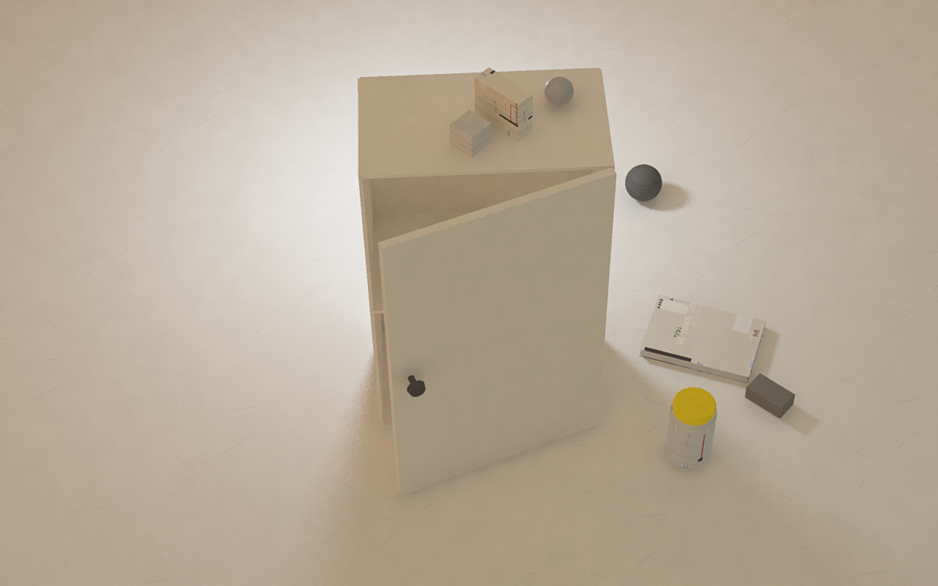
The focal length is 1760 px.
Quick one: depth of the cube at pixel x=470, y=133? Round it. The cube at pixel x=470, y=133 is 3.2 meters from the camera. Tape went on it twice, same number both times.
The depth is 3.2 meters.

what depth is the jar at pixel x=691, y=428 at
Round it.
It's 3.6 meters away.

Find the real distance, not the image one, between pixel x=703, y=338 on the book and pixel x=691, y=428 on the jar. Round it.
I get 0.4 meters.

